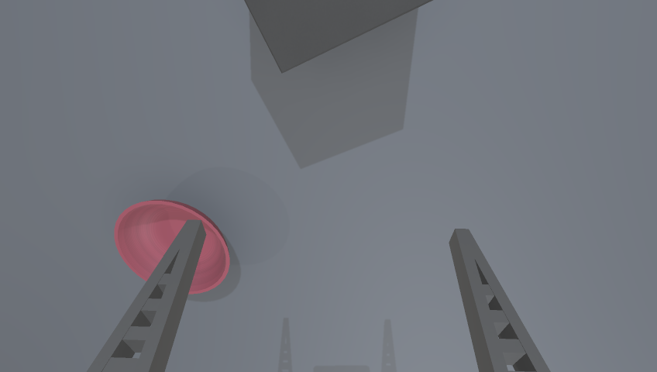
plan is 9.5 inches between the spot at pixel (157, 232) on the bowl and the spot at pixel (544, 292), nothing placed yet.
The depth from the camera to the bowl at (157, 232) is 12.4 inches.
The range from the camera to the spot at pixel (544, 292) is 12.1 inches.
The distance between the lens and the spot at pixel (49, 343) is 16.5 inches.
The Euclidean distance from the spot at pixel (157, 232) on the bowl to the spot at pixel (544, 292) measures 12.9 inches.
